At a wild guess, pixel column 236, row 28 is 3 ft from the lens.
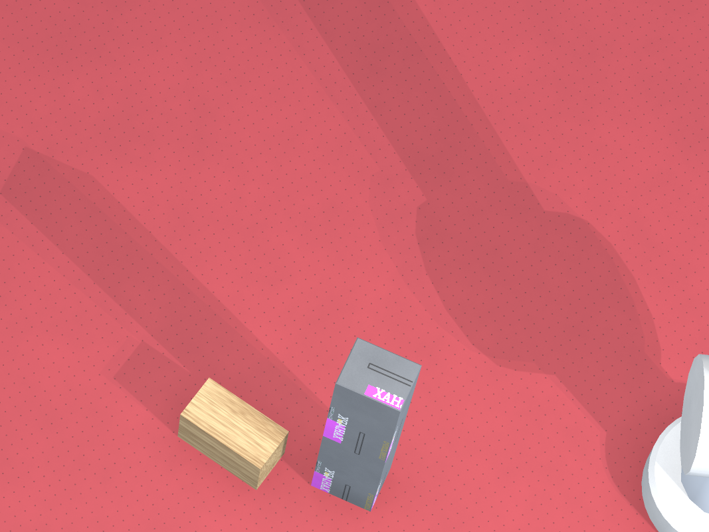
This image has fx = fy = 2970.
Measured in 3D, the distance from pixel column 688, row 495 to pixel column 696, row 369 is 0.4 ft.
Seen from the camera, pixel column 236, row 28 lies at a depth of 7.8 ft.
